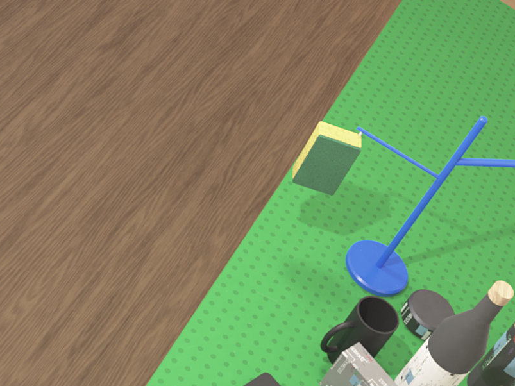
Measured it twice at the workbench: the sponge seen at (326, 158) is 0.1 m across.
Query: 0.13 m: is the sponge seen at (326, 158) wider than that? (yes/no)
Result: no
